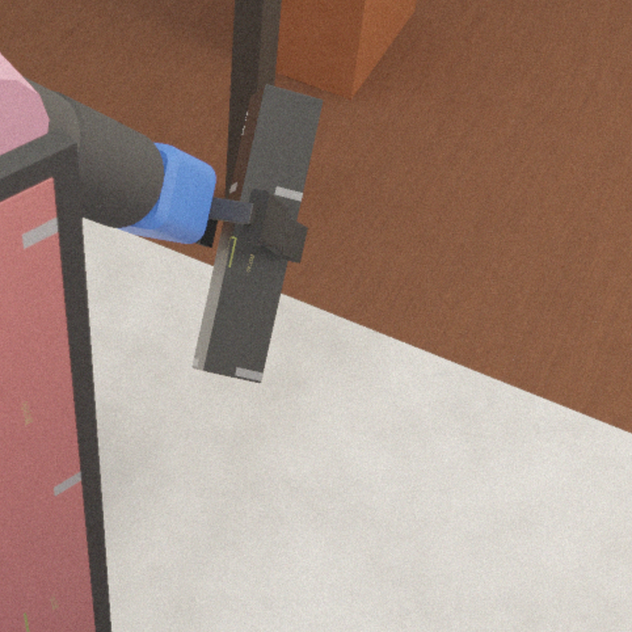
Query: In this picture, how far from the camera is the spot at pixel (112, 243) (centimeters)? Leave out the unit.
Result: 100.8
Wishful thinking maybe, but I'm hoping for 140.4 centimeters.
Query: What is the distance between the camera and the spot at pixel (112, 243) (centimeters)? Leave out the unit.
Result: 100.8
